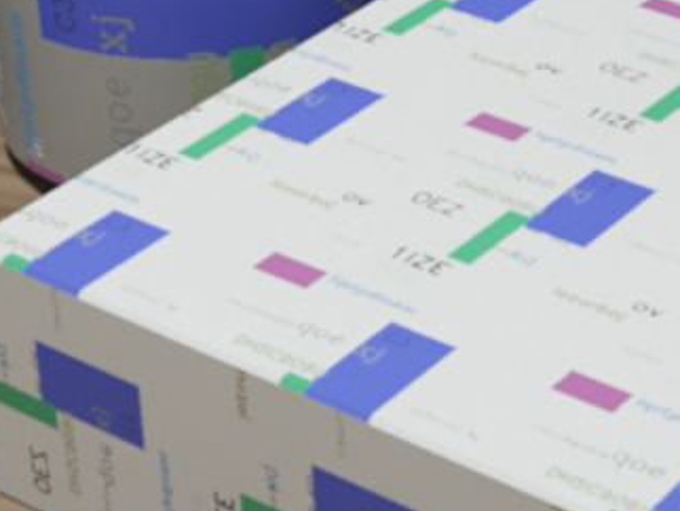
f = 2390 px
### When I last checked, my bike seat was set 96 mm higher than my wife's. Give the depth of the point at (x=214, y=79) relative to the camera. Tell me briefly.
About 418 mm.

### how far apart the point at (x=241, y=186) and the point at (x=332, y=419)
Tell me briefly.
Around 58 mm, point to point.

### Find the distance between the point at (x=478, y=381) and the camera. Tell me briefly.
About 314 mm.

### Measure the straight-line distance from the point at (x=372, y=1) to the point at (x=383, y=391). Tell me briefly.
Somewhere around 131 mm.

